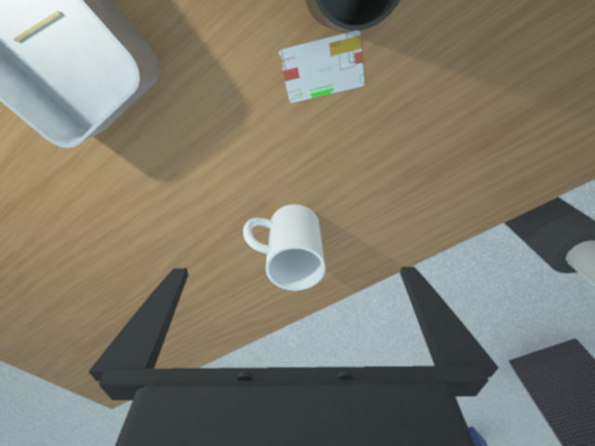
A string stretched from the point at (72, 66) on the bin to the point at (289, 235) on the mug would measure 297 mm.
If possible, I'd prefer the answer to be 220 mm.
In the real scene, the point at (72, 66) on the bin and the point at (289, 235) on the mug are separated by 297 mm, point to point.
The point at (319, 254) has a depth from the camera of 350 mm.
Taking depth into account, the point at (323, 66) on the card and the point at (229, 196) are 201 mm apart.
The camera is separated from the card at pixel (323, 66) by 322 mm.
